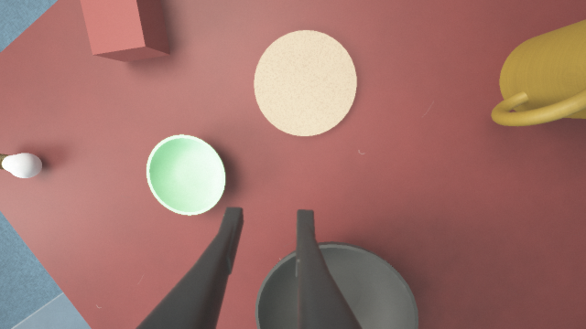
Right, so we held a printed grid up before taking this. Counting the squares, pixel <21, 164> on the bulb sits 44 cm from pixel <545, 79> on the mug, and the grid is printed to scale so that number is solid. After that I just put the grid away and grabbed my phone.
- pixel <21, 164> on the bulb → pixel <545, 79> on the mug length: 44 cm.
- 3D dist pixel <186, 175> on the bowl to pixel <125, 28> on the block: 13.3 cm.
